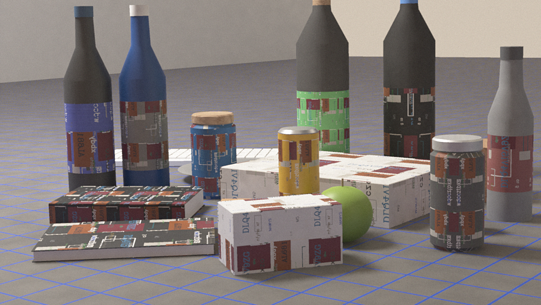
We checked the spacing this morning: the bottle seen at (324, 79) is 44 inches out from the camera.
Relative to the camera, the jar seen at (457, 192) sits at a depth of 31 inches.
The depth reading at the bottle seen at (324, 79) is 44 inches.
